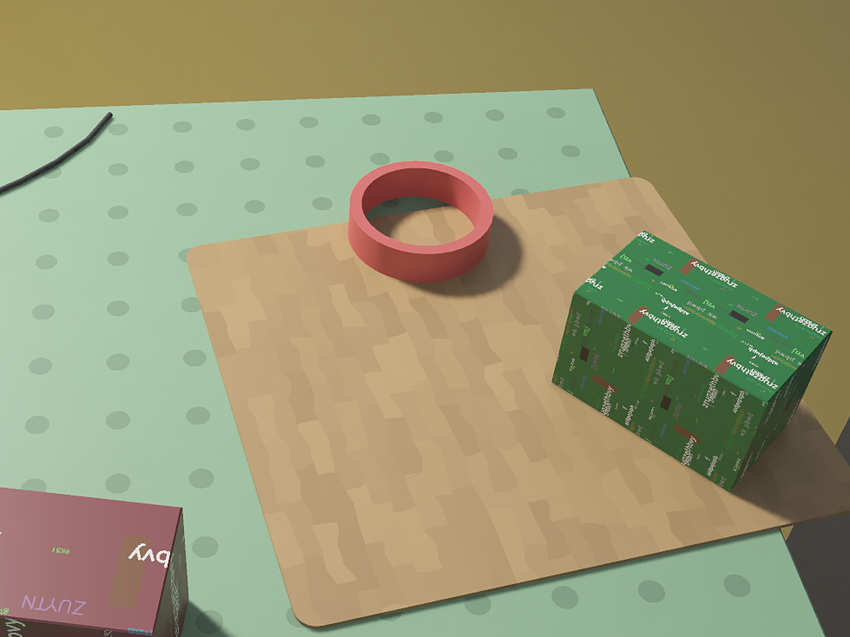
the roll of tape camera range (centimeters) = 79
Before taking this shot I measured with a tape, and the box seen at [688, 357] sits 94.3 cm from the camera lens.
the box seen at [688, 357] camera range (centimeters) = 94.3
